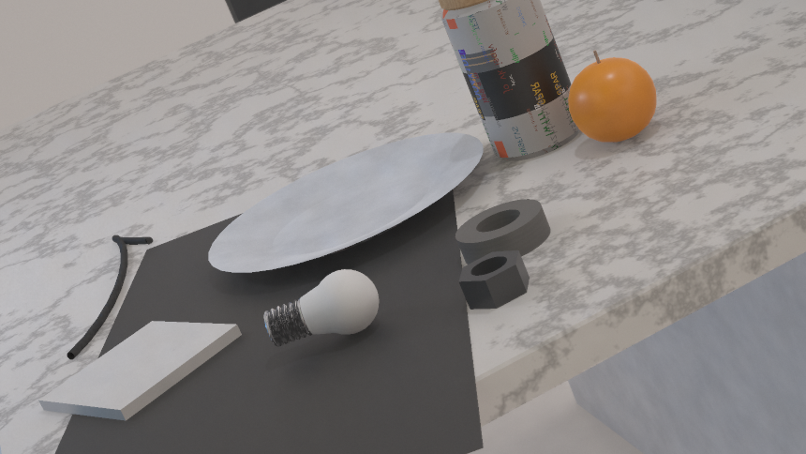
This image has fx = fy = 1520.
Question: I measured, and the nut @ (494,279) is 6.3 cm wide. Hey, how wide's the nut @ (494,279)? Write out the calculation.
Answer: True span = 6.3 cm (from the question)
There's nothing to calculate: the width is 6.3 cm.
